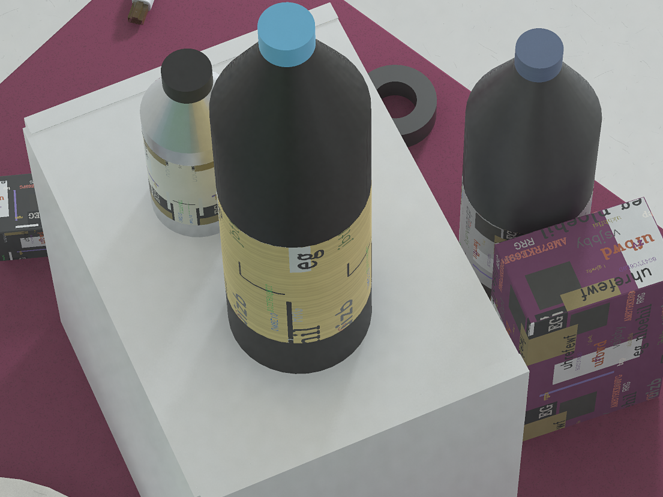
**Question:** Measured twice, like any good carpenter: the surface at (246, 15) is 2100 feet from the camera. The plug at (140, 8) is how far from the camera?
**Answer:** 7.2 feet.

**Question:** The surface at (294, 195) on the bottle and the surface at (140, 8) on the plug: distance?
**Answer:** 2.1 feet.

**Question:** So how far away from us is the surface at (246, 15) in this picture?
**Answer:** It looks closer to 7.3 feet, so I'd double-check that 2100 feet.

